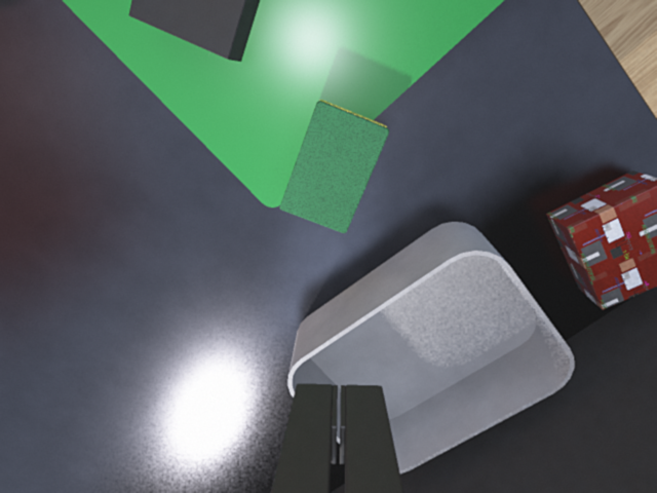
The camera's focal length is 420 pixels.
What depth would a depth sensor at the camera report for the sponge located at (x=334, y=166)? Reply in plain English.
Along the camera's viewing axis, the sponge located at (x=334, y=166) is 38.1 centimetres out.
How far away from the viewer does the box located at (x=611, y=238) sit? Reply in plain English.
The box located at (x=611, y=238) sits 37.4 centimetres from the camera.
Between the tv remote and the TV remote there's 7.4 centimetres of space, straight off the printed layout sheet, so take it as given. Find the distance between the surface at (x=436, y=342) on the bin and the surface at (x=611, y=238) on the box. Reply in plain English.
The straight-line distance between the surface at (x=436, y=342) on the bin and the surface at (x=611, y=238) on the box is 19.7 centimetres.
